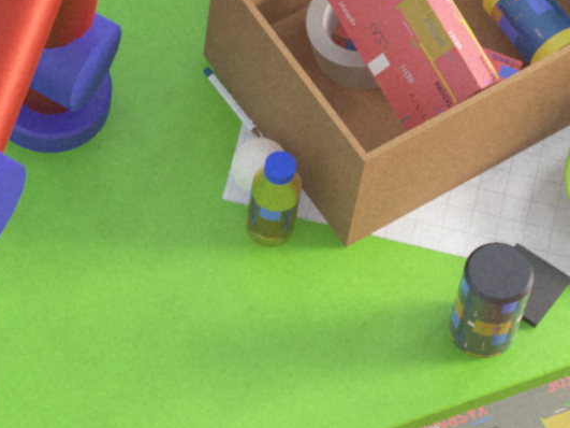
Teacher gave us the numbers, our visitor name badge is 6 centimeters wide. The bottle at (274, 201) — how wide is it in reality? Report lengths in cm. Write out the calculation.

Depth ≈ 299.8 cm
Endpoints: (251, 194), (297, 203)
Size in pixels = √((297 - 251)² + (203 - 194)²) = 47 px
Focal length ≈ 3100 px
Physical size = depth × size in pixels / focal length = 299.8 × 47 / 3100 = 4.5 cm
